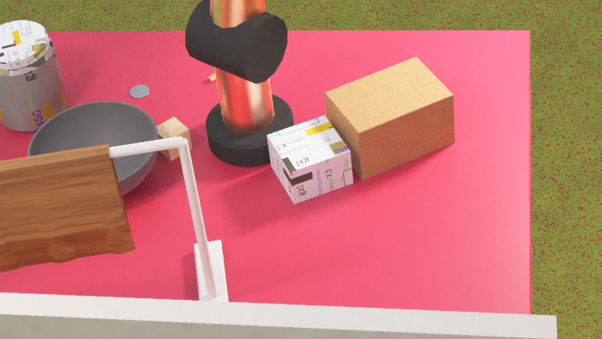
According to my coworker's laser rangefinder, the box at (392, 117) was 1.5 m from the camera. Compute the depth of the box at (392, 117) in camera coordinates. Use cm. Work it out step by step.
Distance ≈ 150.0 cm (from the question)
No estimate is needed, so the answer is 150.0 cm.
